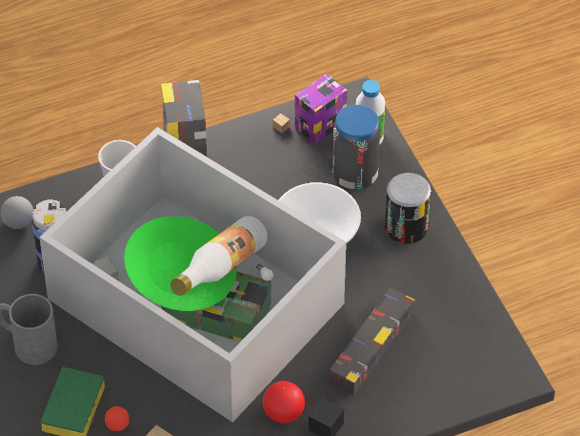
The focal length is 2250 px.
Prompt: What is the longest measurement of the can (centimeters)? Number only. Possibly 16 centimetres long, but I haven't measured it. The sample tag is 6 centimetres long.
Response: 12

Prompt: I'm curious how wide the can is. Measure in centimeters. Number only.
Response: 7

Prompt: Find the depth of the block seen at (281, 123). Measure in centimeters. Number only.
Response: 402

